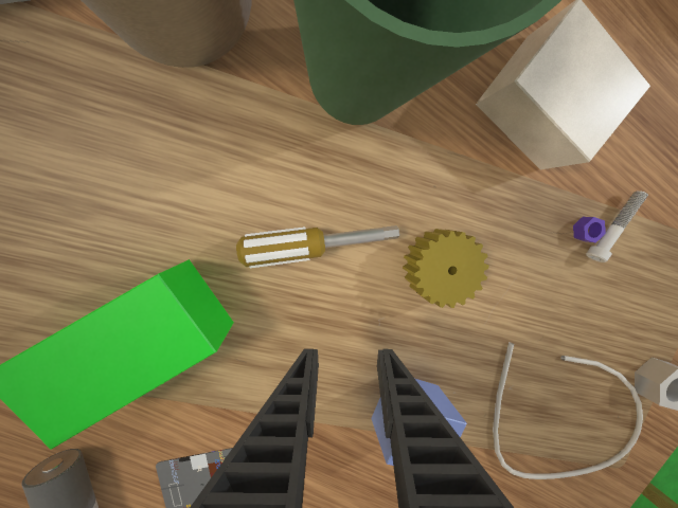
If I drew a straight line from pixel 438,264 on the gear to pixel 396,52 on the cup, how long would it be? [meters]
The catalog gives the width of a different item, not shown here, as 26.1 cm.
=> 0.123
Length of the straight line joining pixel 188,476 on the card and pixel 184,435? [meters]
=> 0.032
